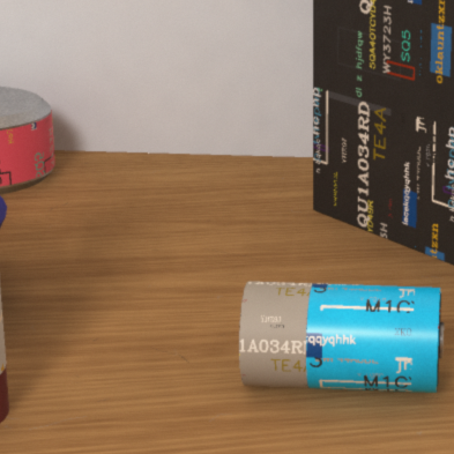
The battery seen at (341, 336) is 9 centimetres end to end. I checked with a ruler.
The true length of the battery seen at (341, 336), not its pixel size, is 9 centimetres.
